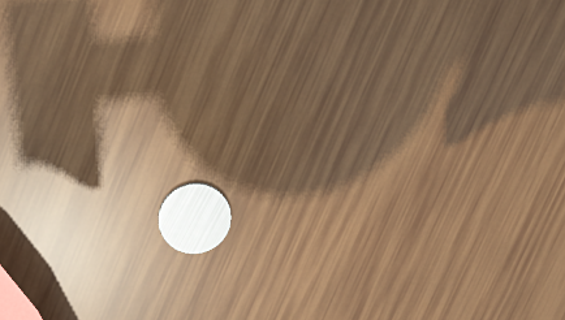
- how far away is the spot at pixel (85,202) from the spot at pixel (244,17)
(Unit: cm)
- around 7.3 cm
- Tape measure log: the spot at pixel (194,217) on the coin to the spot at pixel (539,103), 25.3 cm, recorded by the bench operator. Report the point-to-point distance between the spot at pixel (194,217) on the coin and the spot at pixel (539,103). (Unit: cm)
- 25.3 cm
